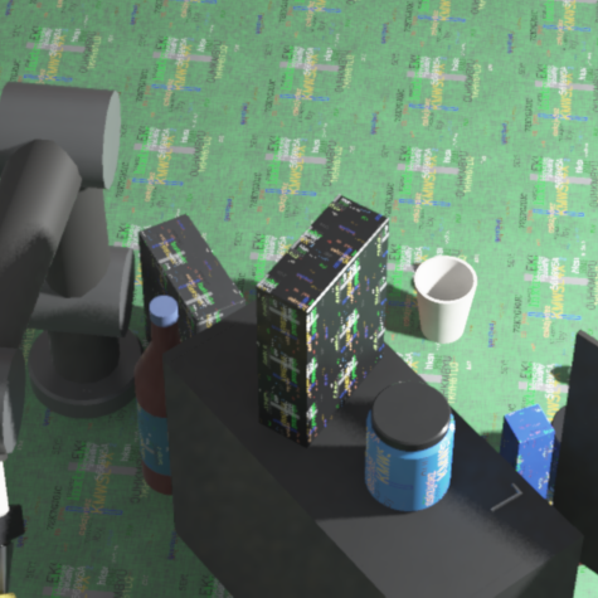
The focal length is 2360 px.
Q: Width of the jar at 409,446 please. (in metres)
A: Roughly 0.08 meters.
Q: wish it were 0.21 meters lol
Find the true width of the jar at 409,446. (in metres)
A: Roughly 0.08 meters.
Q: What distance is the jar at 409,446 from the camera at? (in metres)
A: Roughly 2.29 meters.
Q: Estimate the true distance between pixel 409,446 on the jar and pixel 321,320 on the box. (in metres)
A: Roughly 0.15 meters.
